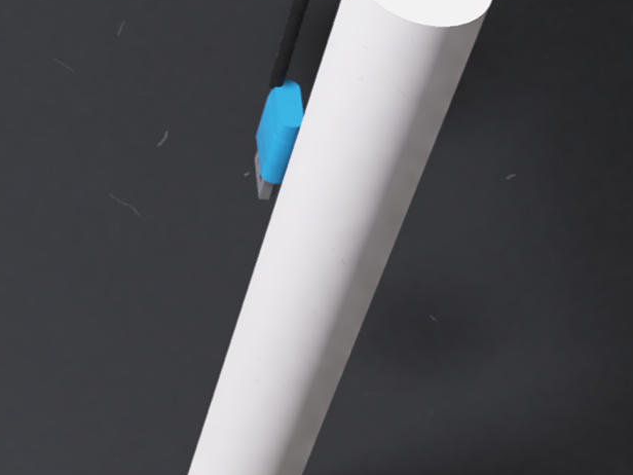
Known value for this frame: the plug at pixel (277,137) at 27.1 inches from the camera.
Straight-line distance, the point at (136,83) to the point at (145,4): 2.1 inches.
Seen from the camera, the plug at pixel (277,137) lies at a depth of 27.1 inches.
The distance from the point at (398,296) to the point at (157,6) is 7.7 inches.
